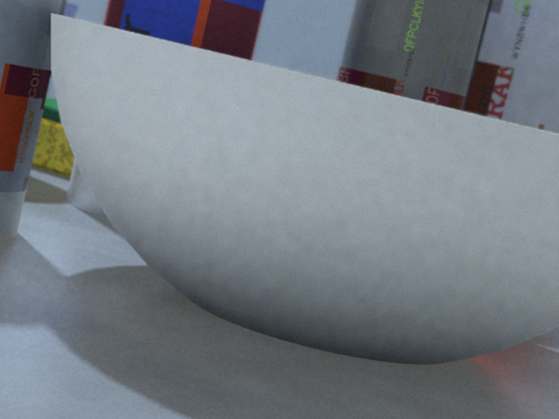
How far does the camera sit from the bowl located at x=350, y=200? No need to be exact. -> 29 cm
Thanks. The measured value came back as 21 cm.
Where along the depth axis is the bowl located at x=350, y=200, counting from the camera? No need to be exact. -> 21 cm
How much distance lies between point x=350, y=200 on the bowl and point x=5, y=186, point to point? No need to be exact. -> 10 cm
